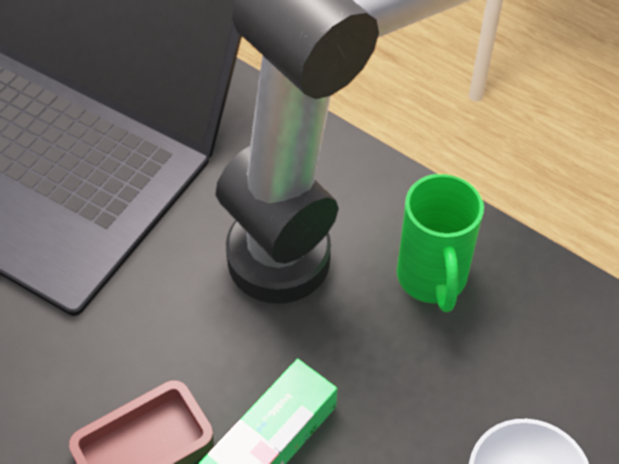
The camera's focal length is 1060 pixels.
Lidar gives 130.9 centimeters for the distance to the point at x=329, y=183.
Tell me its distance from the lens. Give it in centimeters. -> It's 130.9 centimeters away.
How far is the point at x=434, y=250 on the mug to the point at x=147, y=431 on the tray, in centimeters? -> 35.8 centimeters
